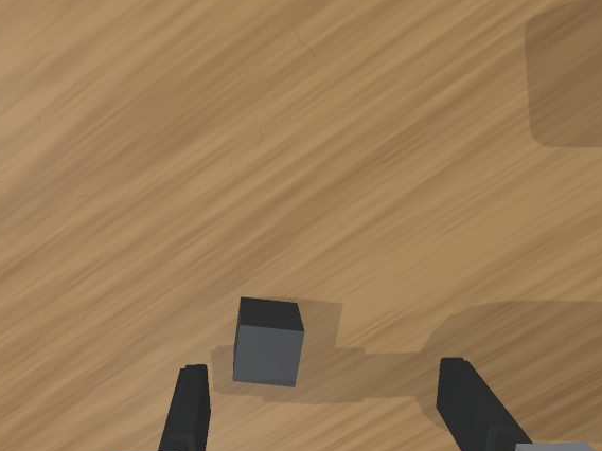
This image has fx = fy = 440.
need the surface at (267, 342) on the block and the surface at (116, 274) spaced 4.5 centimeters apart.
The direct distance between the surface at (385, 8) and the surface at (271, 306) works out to 9.7 centimeters.
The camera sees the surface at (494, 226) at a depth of 15.5 centimeters.
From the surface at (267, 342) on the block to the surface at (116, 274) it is 5.6 centimeters.
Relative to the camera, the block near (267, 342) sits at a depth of 13.4 centimeters.
